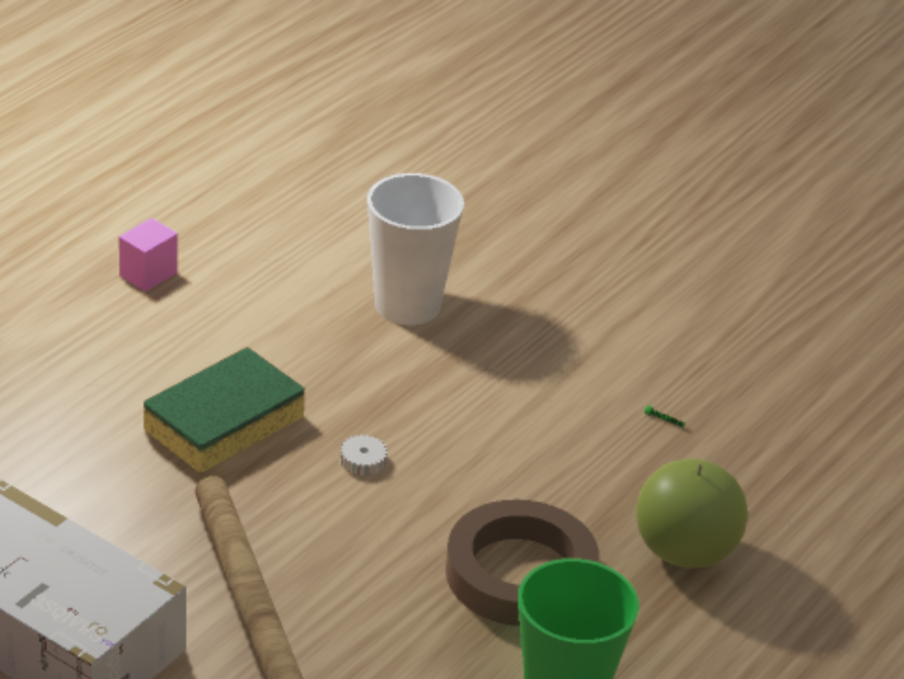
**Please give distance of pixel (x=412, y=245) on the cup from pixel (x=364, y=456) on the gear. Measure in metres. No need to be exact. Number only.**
0.2

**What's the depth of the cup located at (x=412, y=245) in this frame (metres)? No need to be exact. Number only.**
2.1

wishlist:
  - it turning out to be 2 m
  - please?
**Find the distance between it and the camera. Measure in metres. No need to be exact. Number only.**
2.1

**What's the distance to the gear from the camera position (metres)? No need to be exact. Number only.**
2

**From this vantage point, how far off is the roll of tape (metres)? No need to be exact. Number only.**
1.9

